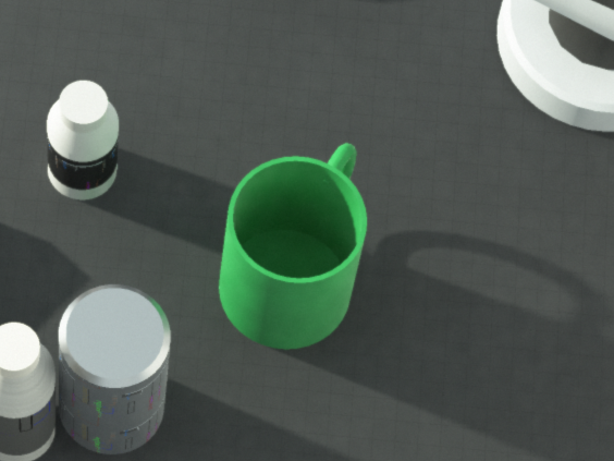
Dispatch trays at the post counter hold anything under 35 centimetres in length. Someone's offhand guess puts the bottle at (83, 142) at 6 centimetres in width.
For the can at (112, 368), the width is 6 centimetres.
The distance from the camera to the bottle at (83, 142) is 180 centimetres.
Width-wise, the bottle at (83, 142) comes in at 4 centimetres.
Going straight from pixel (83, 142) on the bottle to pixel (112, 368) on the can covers 18 centimetres.
